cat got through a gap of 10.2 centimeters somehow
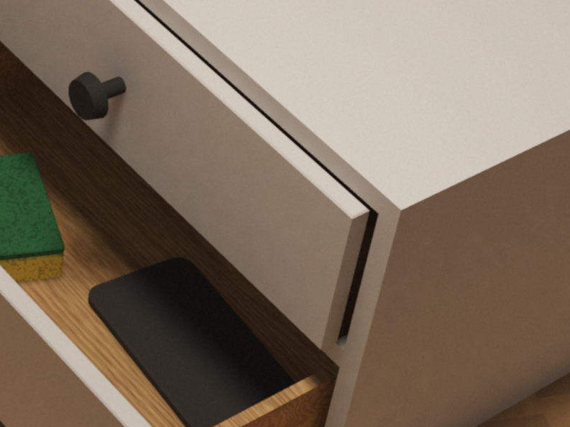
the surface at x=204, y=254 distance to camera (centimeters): 127
